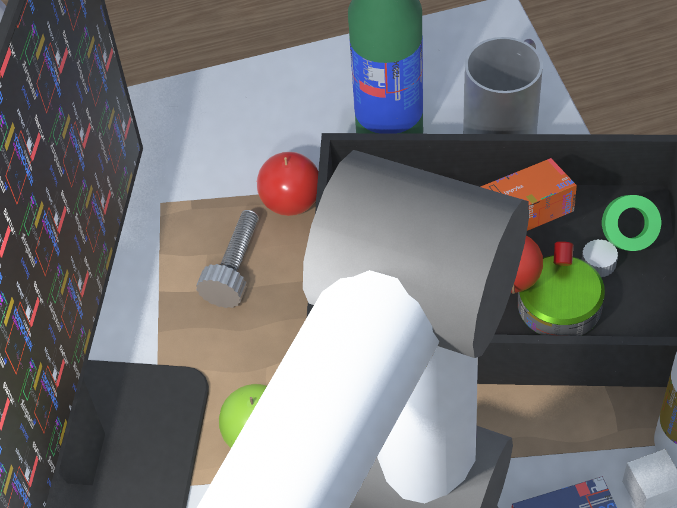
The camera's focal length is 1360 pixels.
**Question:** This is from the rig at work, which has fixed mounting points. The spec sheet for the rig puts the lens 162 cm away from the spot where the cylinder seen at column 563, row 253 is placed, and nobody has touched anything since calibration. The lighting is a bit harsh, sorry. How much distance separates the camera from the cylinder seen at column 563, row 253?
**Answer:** 162 cm

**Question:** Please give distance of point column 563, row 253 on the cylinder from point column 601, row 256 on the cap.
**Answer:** 7.4 cm

